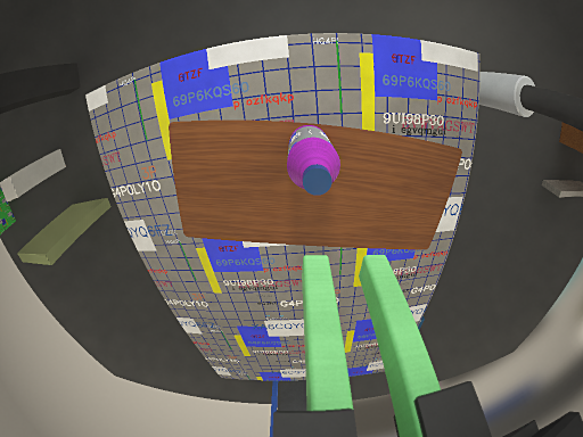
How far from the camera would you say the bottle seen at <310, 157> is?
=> 258 millimeters
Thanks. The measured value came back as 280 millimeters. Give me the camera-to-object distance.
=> 280 millimeters
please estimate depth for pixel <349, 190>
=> 465 millimeters
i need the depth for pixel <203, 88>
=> 365 millimeters
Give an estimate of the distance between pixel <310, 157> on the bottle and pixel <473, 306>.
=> 3072 millimeters
